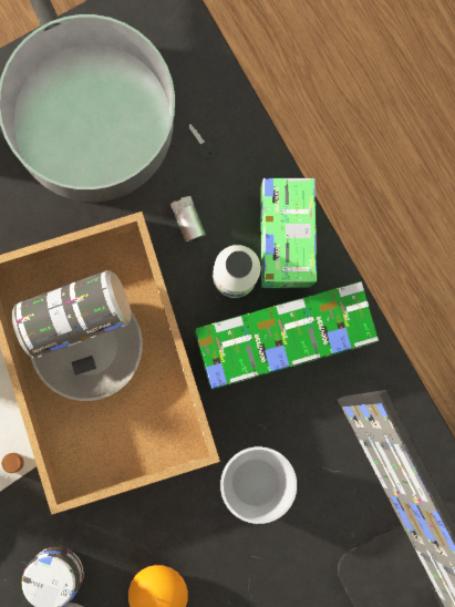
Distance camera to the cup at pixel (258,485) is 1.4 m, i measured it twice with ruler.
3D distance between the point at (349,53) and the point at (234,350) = 0.8 m
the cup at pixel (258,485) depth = 1.4 m
